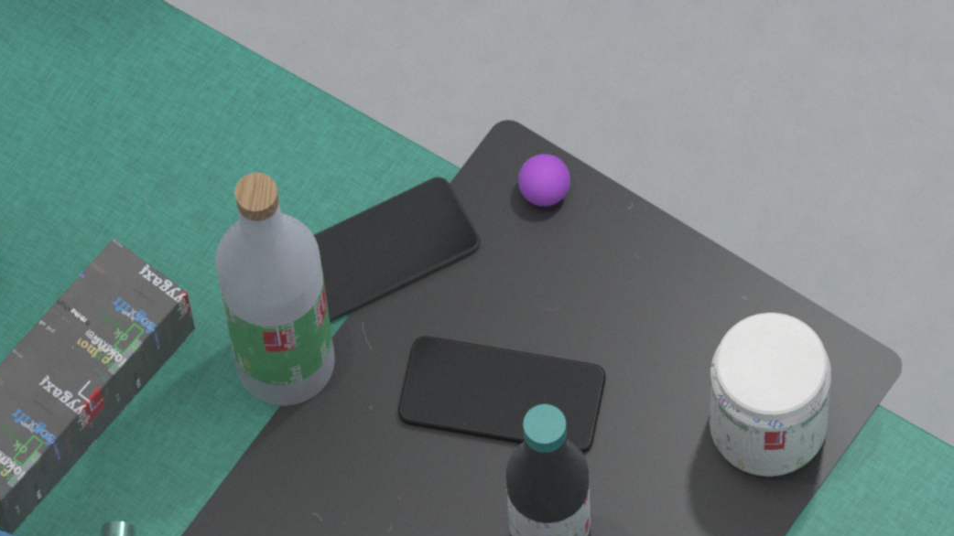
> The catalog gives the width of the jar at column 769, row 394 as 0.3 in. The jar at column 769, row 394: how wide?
It looks closer to 0.3 ft, so I'd double-check that 0.3 in.
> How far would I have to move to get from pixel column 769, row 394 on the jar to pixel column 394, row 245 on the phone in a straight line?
About 1.1 ft
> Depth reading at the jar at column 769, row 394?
About 12.1 ft
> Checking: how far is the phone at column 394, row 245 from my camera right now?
About 12.7 ft
